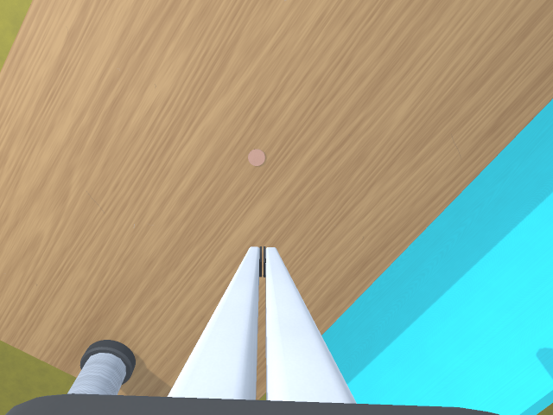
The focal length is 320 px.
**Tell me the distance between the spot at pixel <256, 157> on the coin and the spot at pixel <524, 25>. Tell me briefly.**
Looks like 15 inches.

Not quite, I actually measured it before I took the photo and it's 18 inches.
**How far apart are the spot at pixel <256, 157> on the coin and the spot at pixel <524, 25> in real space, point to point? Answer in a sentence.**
The stated value is 18 inches.

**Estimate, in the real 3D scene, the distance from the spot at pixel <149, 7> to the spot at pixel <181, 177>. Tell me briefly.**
10.3 inches

